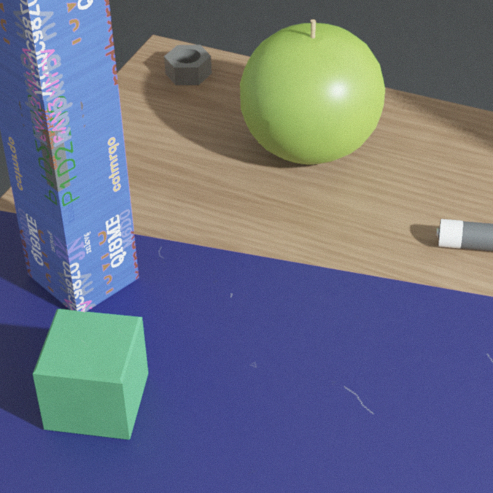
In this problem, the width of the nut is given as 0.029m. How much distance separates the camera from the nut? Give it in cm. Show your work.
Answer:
Physical size = 2.9 cm, as given
Opposite edges: (165, 64), (211, 64)
Size in the image = 211 − 165 = 46 px
Focal length ≈ 1190 px
Distance = focal length × physical size ÷ size in the image = 1190 × 2.9 ÷ 46 = 75.0 cm
